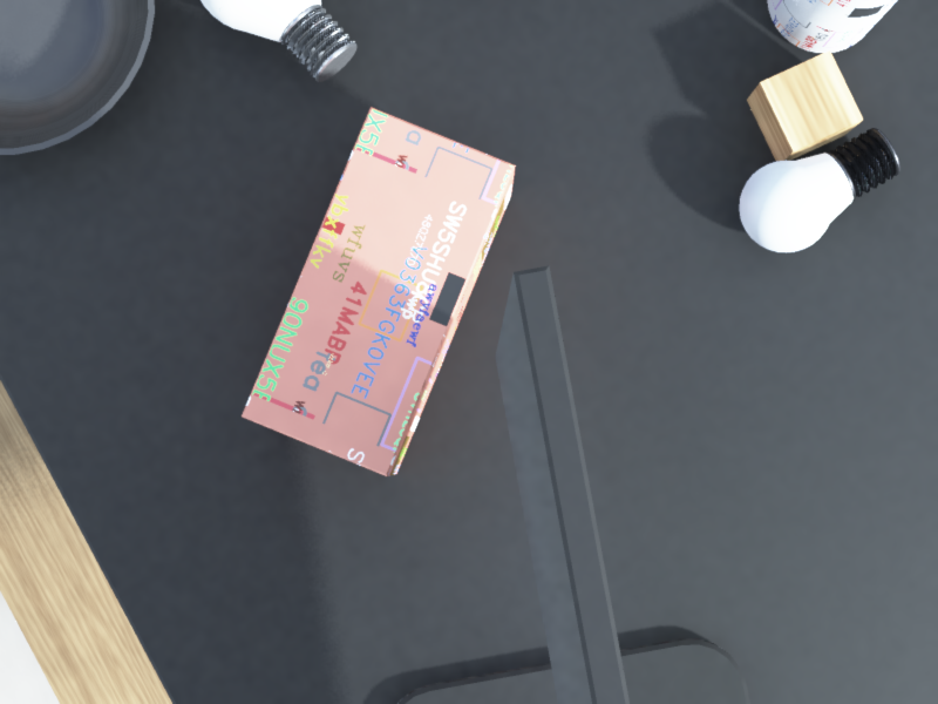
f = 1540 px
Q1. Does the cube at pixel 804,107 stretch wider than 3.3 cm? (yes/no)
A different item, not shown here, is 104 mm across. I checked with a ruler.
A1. yes

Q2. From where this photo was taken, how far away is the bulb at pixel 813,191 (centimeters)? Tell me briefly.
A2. It's about 69.2 cm away.

